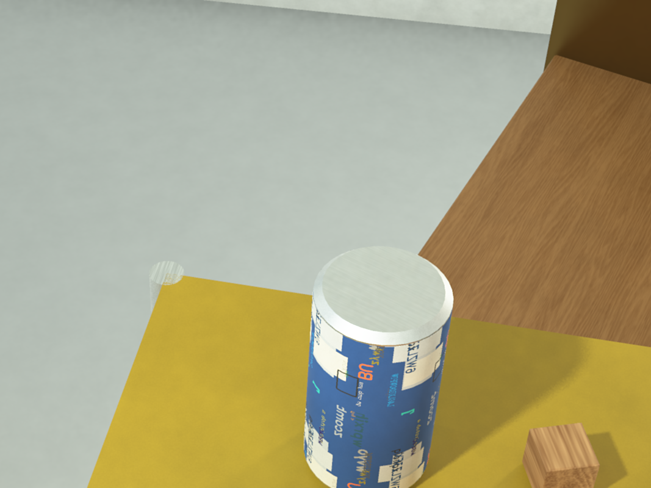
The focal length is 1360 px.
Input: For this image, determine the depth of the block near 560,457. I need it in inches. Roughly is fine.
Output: 27 inches.
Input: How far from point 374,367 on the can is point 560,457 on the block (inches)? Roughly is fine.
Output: 5 inches.
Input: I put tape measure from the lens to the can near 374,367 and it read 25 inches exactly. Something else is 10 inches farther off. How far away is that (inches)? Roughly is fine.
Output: 35 inches.
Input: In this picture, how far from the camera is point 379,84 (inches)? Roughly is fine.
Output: 128 inches.
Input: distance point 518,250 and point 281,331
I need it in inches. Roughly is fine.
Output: 27 inches.
